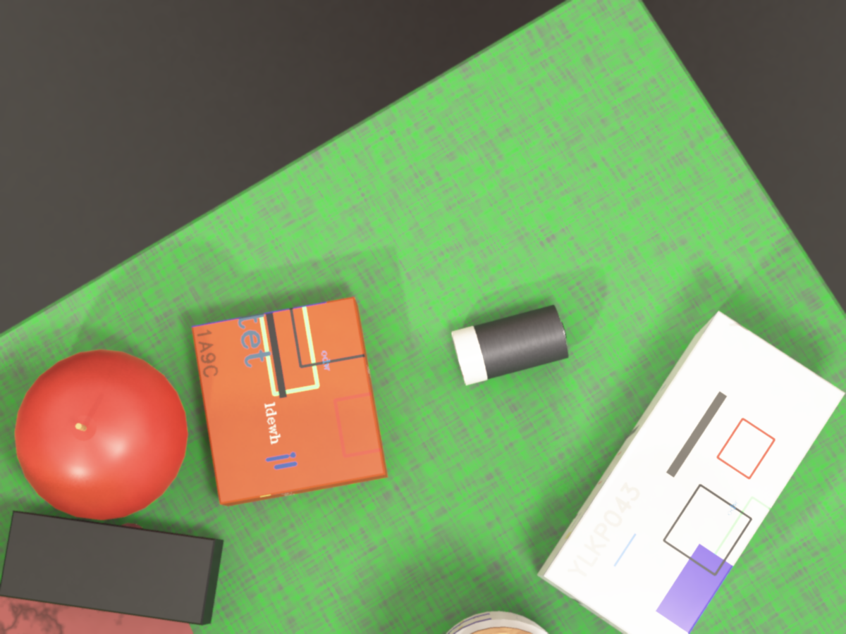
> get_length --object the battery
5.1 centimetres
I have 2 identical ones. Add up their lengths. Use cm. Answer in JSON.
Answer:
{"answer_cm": 10.2}
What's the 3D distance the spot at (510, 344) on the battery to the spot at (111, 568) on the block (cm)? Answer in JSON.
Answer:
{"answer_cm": 20.8}
